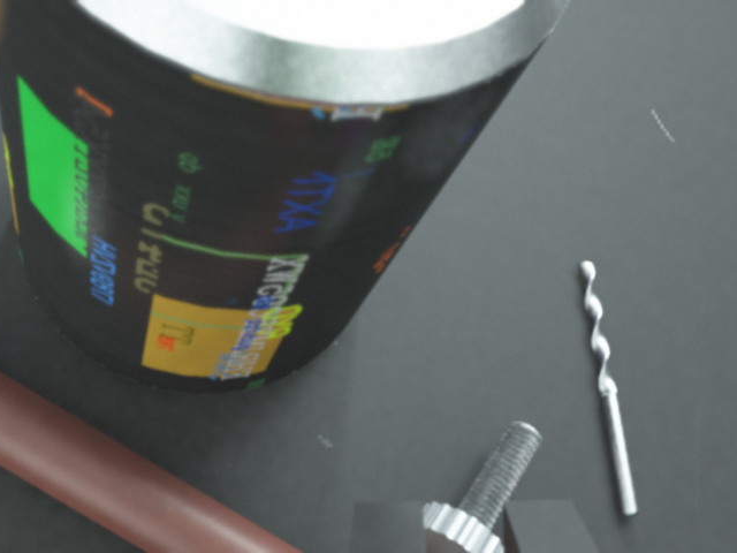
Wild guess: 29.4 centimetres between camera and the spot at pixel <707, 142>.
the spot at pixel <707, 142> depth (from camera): 25.6 centimetres.
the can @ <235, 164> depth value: 10.5 centimetres.
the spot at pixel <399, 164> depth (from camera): 11.1 centimetres.
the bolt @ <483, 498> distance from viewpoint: 18.1 centimetres.
